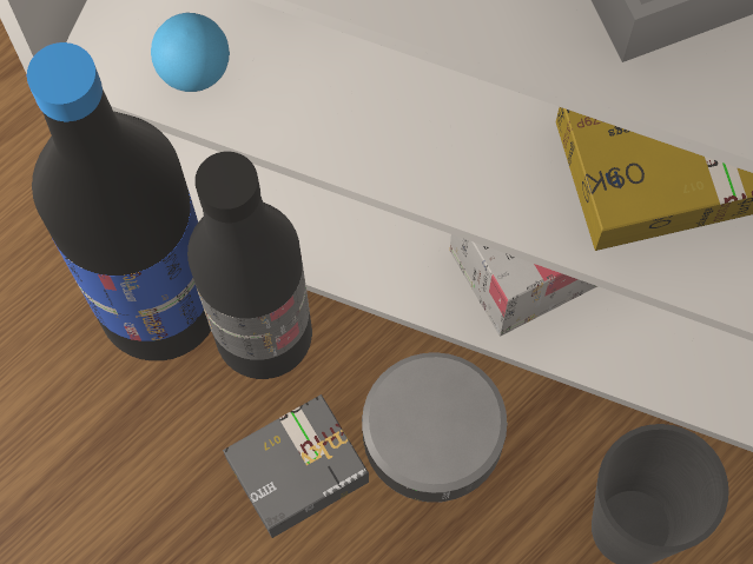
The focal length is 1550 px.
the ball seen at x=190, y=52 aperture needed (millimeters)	38
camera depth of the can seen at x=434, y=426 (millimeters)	902
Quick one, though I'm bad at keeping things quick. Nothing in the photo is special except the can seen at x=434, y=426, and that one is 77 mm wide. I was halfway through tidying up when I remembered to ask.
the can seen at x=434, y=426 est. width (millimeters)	77
